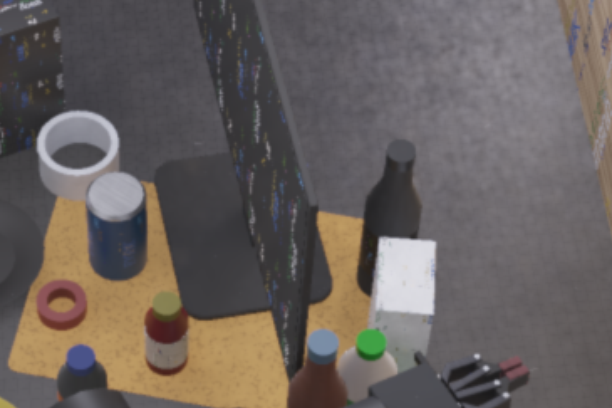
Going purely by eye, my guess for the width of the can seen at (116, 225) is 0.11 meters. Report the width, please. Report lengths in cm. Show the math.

Depth ≈ 232.1 cm
Opposite edges: (88, 226), (146, 226)
Span in pixels = 146 - 88 = 58 px
Focal length ≈ 2160 px
Actual span = depth · span in pixels / focal length = 232.1 · 58 / 2160 = 6.2 cm
